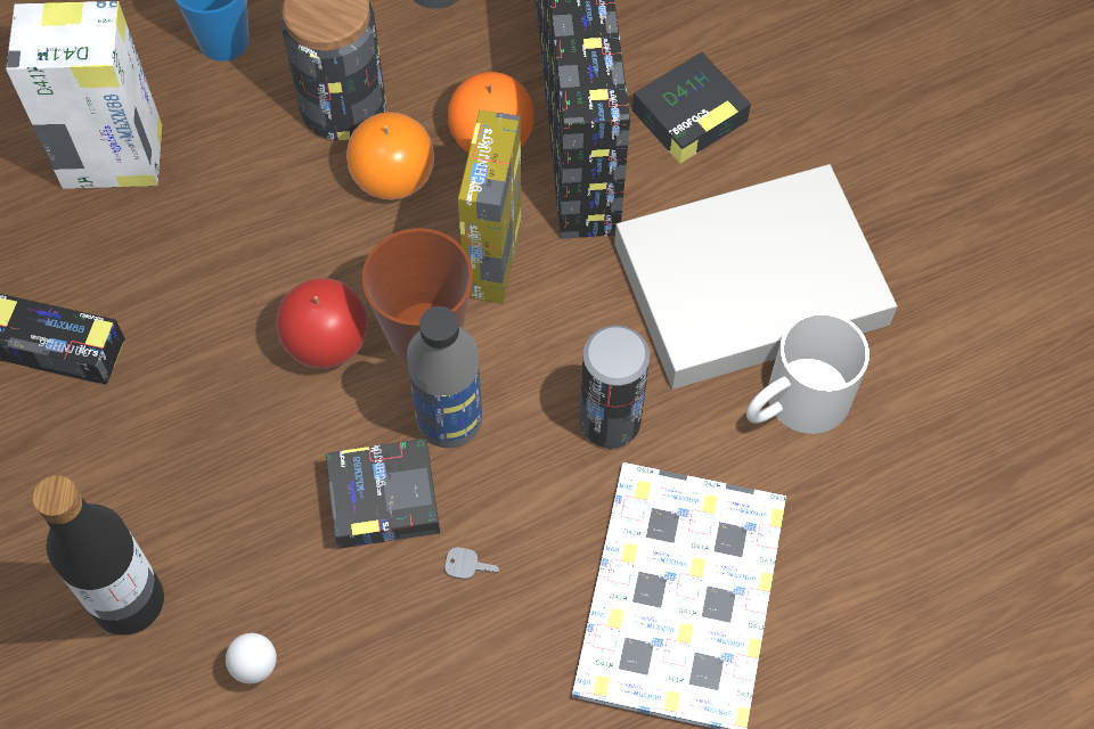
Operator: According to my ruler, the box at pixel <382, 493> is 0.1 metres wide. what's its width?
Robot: 0.1 metres.
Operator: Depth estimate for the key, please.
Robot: 1.64 metres.
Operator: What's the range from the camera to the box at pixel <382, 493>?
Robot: 1.64 metres.
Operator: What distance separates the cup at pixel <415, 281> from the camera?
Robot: 1.73 metres.
